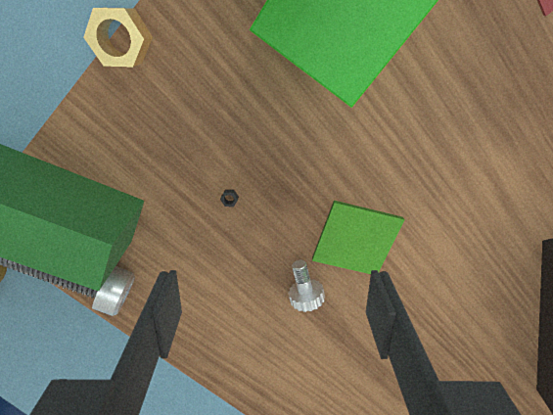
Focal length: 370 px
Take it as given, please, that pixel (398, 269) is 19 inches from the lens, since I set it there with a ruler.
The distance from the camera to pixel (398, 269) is 19 inches.
